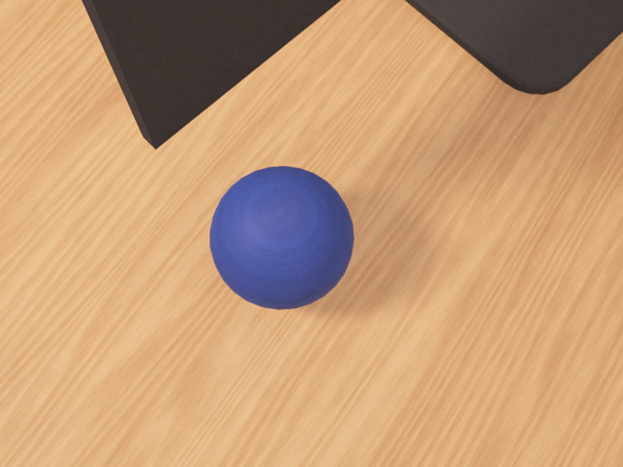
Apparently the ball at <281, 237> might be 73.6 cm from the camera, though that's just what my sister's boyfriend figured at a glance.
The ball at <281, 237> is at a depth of 29.5 cm.
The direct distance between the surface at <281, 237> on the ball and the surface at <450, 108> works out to 14.9 cm.
